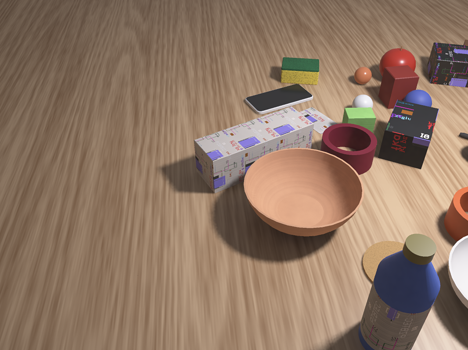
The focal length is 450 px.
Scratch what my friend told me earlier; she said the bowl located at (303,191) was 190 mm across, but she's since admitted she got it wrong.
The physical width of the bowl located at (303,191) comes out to 184 mm.
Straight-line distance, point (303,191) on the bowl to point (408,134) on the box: 215 mm.
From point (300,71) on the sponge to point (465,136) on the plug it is 380 mm.
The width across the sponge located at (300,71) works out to 85 mm.
